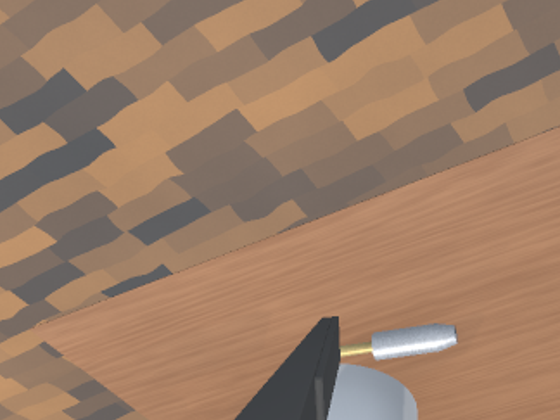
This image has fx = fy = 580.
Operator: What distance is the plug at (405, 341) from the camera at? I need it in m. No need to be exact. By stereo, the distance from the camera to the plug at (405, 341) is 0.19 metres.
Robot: 0.19 metres.
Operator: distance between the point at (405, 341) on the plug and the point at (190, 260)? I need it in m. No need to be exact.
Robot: Around 0.07 metres.
